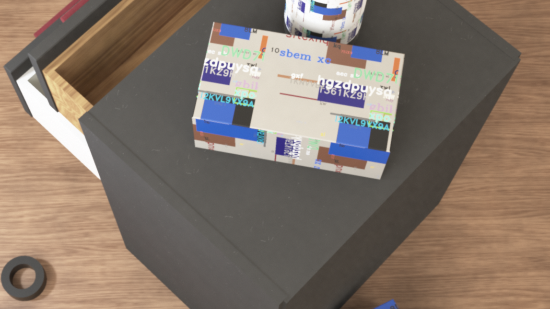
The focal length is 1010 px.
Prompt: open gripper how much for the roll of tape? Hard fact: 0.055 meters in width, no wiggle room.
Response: 0.055 meters

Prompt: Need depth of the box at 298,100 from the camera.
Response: ~0.794 meters

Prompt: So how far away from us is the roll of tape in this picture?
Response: ~1.194 meters

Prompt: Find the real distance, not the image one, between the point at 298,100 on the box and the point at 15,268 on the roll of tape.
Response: ~0.534 meters

